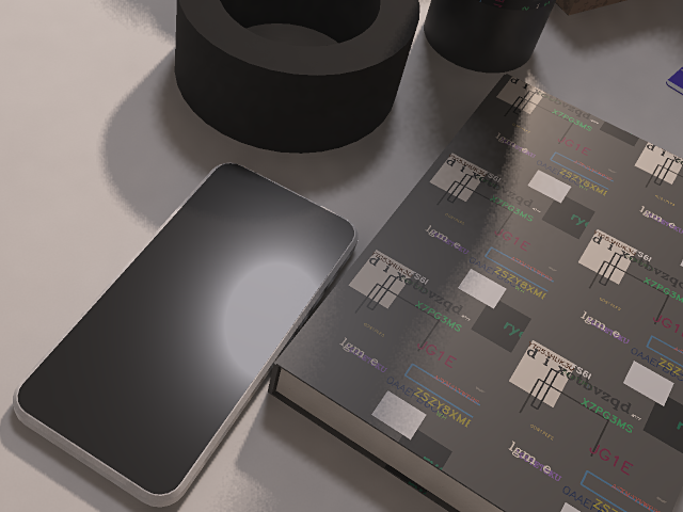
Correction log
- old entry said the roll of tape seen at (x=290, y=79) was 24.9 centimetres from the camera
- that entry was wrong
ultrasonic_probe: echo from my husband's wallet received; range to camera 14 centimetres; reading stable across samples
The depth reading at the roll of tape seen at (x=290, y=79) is 37.5 centimetres.
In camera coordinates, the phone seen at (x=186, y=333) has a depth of 33.8 centimetres.
